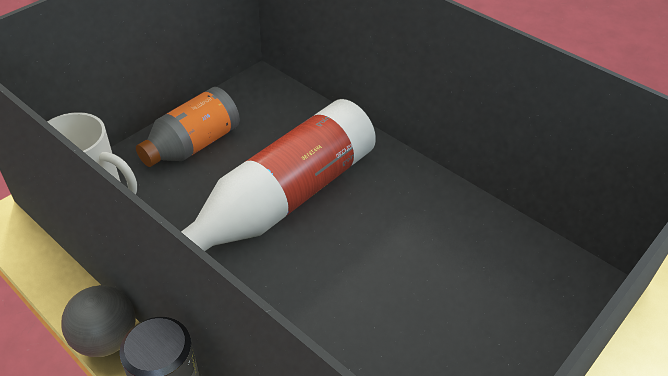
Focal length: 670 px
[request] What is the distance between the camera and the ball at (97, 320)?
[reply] Roughly 59.9 centimetres.
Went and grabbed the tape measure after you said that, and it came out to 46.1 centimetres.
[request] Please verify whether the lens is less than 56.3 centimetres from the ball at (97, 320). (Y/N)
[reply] Y
